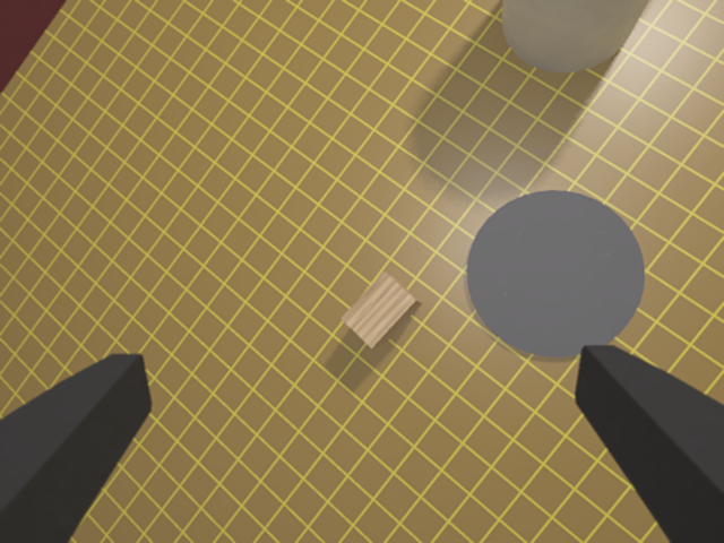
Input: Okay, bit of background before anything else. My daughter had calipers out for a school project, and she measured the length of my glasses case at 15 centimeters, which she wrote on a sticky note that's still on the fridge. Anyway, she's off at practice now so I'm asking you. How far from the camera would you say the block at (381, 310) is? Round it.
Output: 27 centimeters
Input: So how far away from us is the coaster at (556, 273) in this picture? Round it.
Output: 28 centimeters
